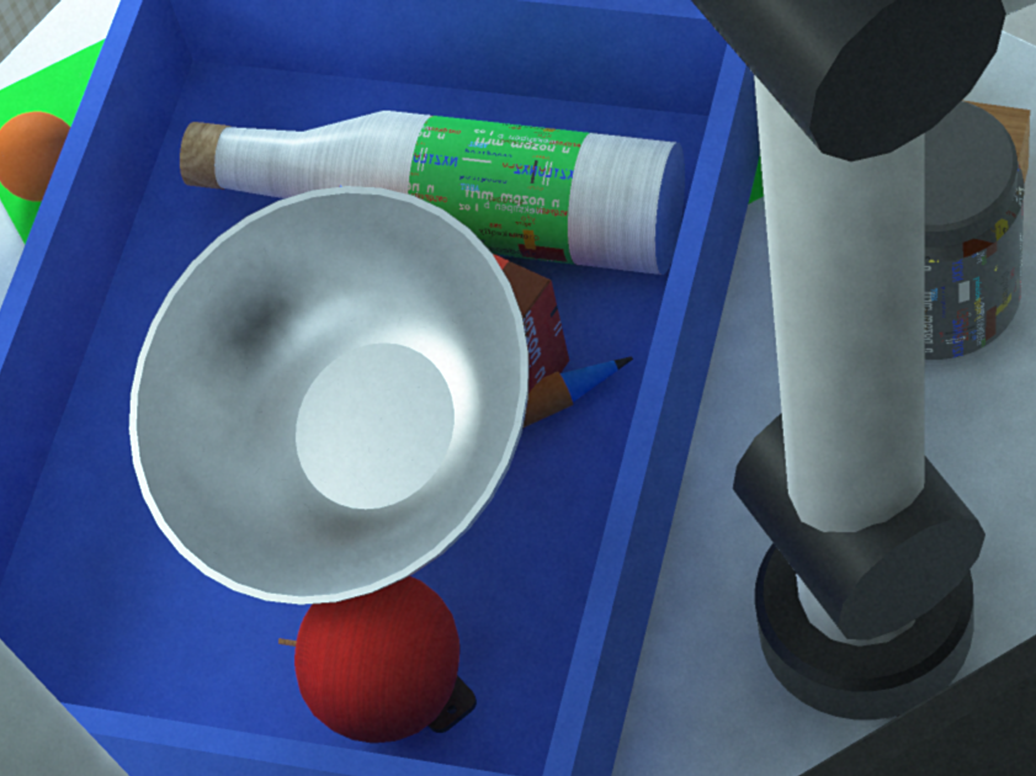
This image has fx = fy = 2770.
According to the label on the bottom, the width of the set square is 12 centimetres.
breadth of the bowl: 17 centimetres
